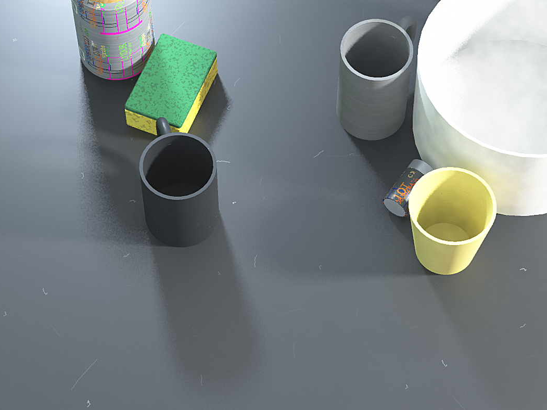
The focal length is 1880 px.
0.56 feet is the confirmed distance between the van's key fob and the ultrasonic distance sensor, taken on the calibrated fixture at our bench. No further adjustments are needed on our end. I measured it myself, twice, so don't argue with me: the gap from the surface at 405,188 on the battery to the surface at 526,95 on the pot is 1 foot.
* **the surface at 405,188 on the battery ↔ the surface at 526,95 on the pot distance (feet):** 1
